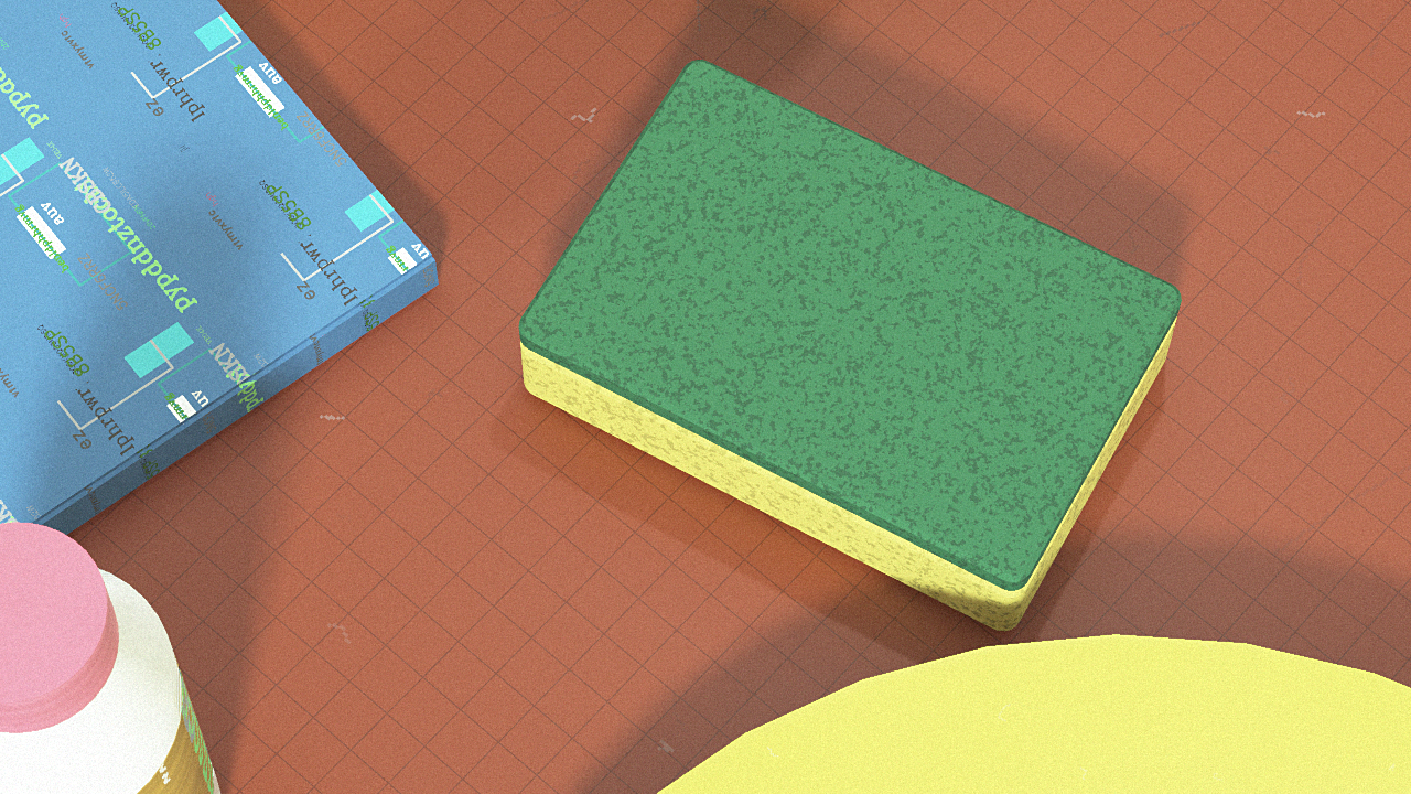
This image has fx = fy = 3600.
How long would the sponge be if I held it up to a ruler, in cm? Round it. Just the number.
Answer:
11
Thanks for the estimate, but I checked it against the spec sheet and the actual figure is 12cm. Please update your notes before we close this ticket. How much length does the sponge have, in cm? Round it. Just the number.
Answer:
12
